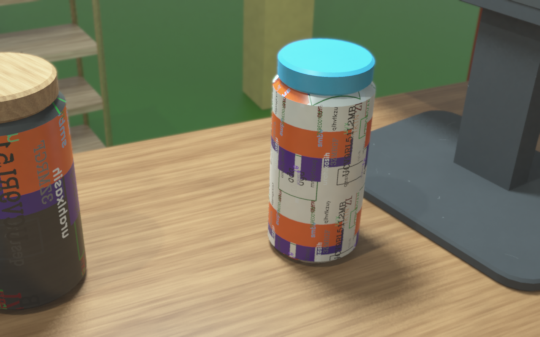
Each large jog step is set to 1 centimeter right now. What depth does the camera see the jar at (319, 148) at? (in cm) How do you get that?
Actual size ≈ 6.2 cm
Edges: (271, 148), (367, 153)
Size in pixels = √((367 - 271)² + (153 - 148)²) = 96 px
Focal length ≈ 700 px
Depth = focal length · actual size / size in pixels = 700 · 6.2 / 96 = 45.2 cm
